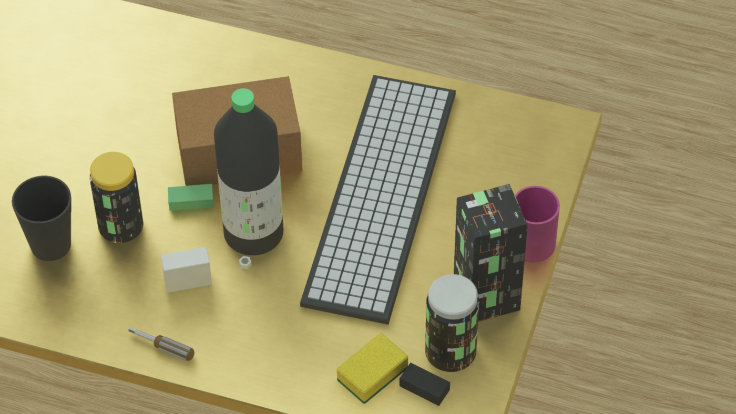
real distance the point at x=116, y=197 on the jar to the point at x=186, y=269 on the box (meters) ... 0.14
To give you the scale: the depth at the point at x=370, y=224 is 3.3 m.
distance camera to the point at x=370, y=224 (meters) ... 3.3
